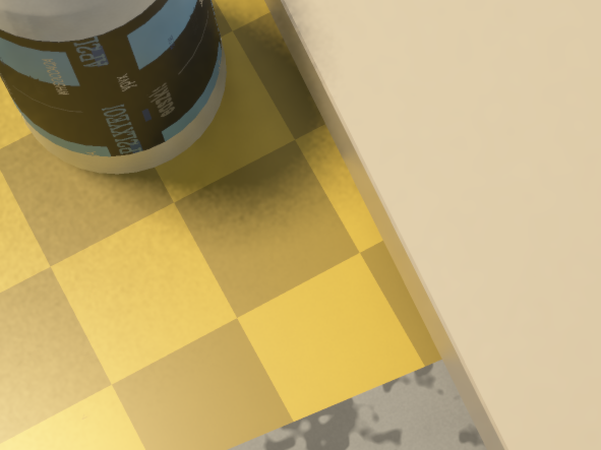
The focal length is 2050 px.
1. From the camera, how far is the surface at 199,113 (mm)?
587
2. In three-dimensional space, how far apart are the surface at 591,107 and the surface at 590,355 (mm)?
69
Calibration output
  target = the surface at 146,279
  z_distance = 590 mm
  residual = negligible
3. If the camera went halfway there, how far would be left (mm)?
295
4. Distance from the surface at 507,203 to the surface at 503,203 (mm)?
1
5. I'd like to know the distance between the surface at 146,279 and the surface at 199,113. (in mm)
50
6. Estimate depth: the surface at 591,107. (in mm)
555
